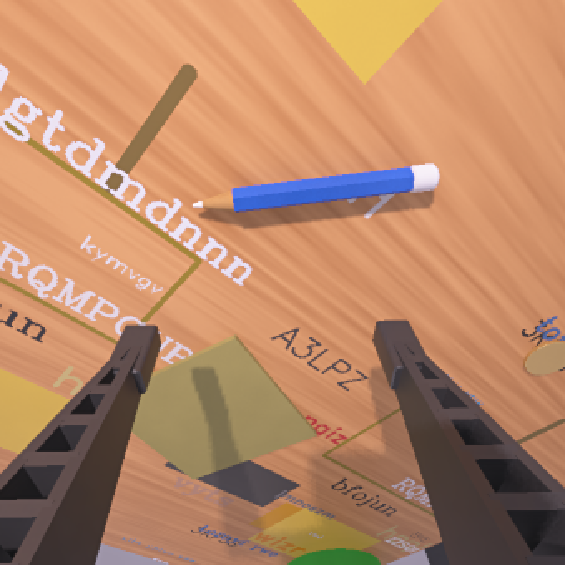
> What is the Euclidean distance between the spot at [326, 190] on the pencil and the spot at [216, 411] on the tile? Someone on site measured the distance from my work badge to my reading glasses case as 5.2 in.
5.6 in
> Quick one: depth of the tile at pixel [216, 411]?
8.2 in
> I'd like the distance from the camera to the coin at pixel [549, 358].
7.9 in
